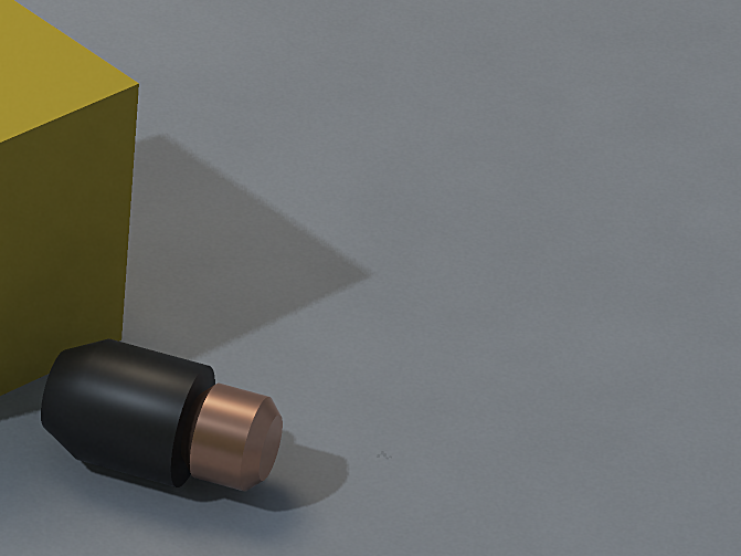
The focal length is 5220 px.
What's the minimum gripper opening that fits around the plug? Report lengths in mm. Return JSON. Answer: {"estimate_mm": 21}
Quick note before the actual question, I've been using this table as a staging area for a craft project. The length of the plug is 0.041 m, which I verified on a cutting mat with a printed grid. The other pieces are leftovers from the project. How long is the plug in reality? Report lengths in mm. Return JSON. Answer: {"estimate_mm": 41}
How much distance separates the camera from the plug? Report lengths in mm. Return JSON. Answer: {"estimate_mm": 886}
